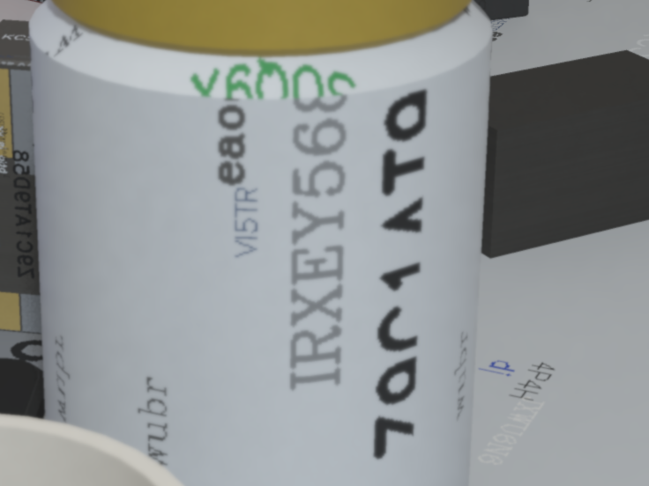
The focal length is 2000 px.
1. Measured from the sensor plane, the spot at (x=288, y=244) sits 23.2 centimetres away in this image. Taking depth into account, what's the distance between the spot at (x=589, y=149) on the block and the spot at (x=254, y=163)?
14.6 centimetres.
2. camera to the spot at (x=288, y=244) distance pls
23.2 centimetres.
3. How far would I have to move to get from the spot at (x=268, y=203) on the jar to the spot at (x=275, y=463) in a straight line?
3.4 centimetres.
